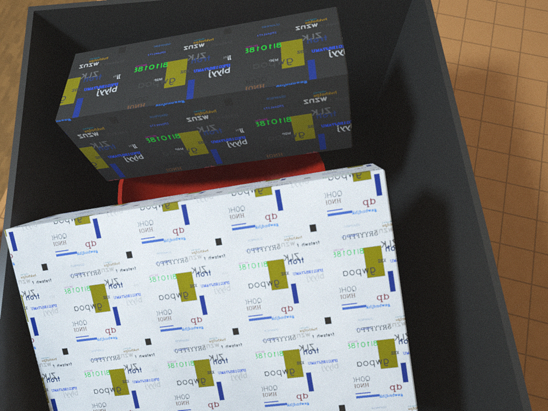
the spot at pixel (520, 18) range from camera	23.6 in
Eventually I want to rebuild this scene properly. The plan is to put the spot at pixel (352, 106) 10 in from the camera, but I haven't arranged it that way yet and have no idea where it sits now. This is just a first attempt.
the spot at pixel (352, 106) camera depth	20.1 in
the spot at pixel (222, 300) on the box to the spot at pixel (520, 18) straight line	22.6 in
